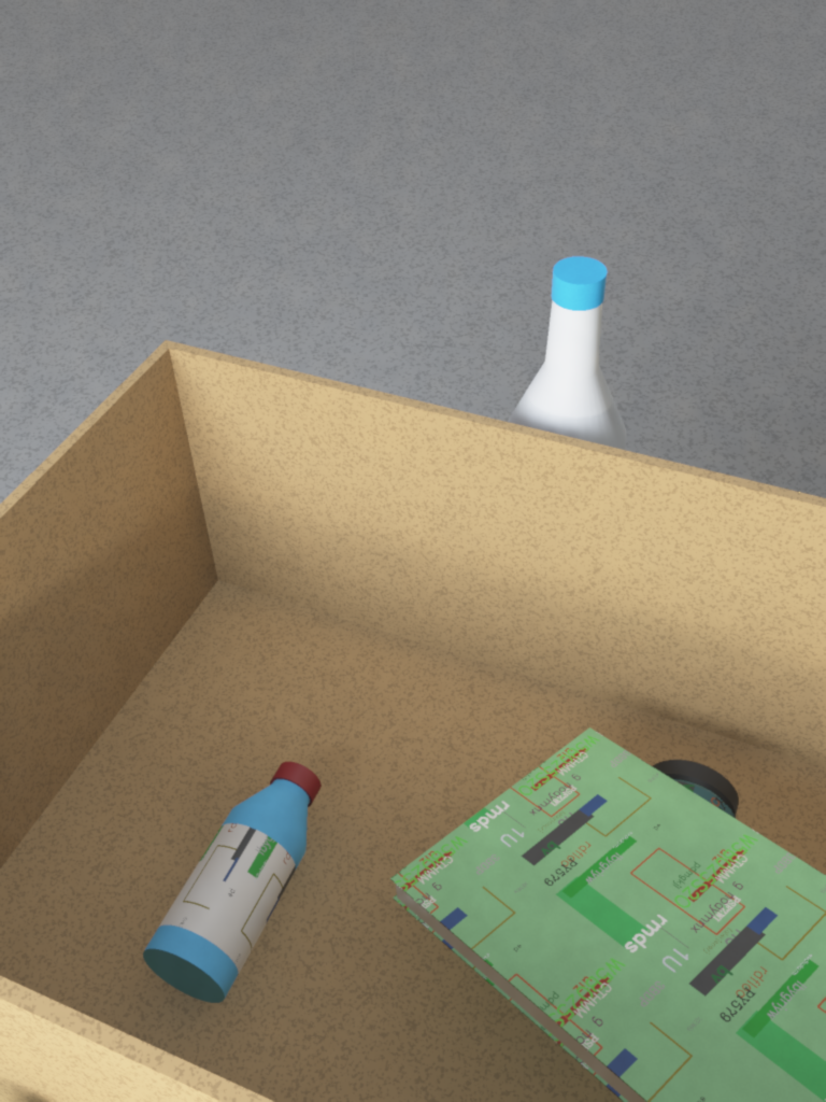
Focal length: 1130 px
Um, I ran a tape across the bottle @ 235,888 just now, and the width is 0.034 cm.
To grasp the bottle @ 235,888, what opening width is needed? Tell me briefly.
Roughly 5.1 cm. The 0.034 cm figure must have the wrong number or unit.
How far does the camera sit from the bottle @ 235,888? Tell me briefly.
The depth is 64.1 cm.
